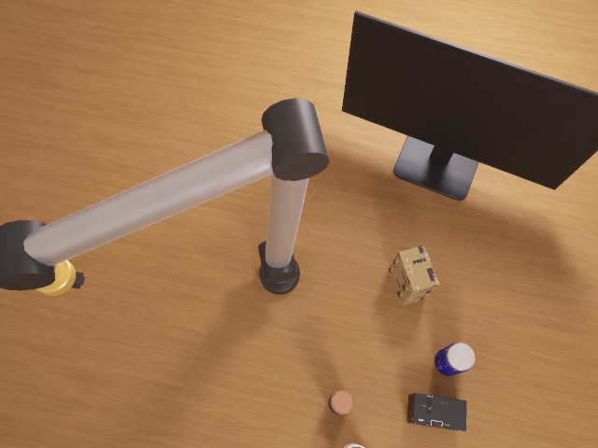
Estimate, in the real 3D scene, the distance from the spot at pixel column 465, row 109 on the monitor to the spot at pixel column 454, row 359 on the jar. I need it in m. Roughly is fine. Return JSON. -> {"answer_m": 0.59}
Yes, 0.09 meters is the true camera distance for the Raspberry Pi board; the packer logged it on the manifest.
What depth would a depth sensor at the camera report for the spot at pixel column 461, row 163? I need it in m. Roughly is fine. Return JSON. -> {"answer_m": 1.51}
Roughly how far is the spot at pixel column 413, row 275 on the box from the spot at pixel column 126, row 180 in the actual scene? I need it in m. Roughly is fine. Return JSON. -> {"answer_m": 0.86}
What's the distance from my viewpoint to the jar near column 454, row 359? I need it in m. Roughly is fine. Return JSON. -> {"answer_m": 1.19}
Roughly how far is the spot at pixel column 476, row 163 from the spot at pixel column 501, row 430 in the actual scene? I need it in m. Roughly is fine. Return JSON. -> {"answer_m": 0.72}
